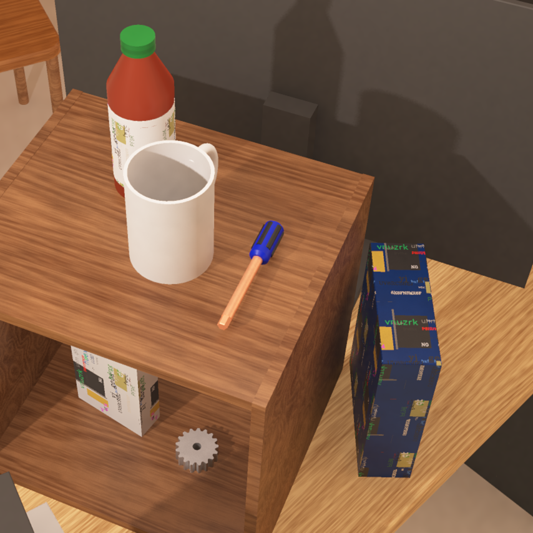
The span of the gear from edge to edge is 47 mm.
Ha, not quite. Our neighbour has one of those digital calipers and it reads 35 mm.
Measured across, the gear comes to 35 mm.
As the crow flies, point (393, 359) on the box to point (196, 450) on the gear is 199 mm.
